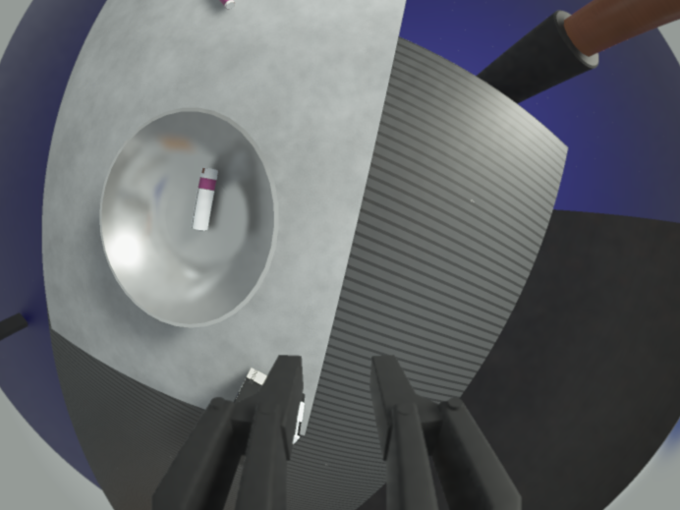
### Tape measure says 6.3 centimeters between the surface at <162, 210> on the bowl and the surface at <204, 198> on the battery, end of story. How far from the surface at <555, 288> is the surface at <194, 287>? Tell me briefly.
I get 59.4 centimeters.

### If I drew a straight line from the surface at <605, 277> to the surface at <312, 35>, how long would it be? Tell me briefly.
It comes to 54.9 centimeters.

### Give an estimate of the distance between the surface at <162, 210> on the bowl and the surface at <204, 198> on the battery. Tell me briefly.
From what you told me, 6.3 centimeters.

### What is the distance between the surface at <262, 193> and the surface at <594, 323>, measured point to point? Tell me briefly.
I get 51.5 centimeters.

